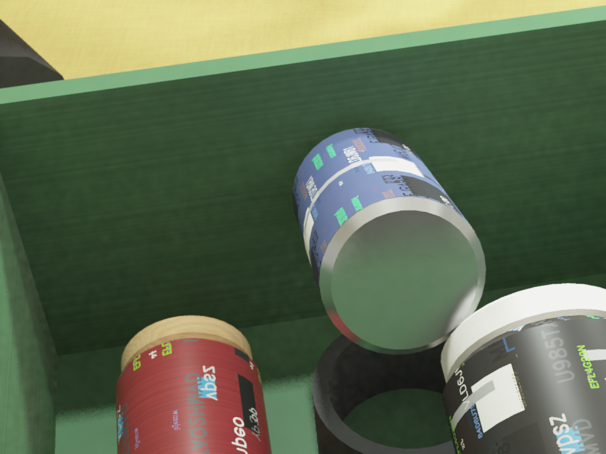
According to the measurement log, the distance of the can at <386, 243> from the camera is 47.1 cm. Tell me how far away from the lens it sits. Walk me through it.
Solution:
Distance = 47.1 cm, as given
Answer: 47.1 cm
